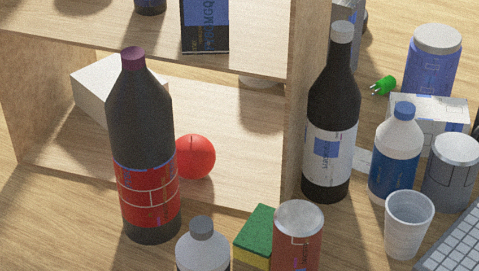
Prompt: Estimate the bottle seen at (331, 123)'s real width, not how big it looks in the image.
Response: Looks like 74 millimeters.

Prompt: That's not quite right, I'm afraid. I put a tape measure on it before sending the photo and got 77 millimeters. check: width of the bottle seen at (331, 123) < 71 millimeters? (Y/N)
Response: N

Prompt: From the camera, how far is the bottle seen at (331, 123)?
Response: Depth: 1026 millimeters.

